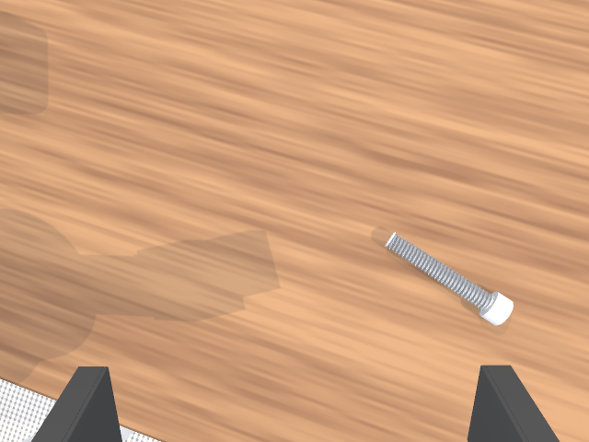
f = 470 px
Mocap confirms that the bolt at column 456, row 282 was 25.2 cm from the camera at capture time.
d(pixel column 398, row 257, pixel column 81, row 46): 23.9 cm
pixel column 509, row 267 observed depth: 26.1 cm
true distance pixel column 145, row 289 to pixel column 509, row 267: 21.1 cm
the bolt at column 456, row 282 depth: 25.2 cm
